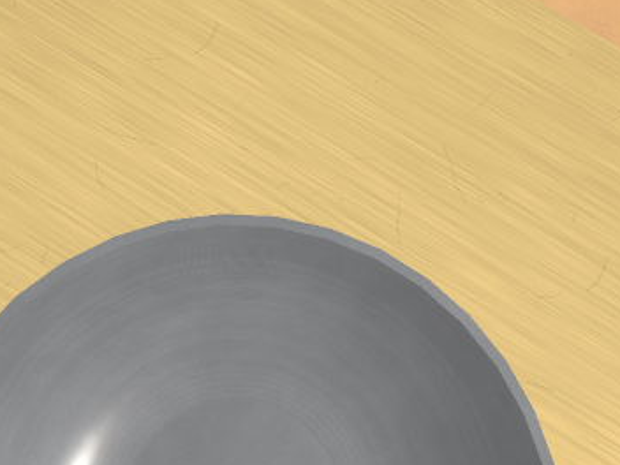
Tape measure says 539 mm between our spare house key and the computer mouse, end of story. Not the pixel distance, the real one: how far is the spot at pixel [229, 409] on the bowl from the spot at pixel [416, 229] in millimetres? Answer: 87
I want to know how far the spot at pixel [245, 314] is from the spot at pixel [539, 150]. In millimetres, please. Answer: 120
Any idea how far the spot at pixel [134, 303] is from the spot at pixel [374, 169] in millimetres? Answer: 96
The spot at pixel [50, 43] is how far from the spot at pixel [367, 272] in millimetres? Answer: 142
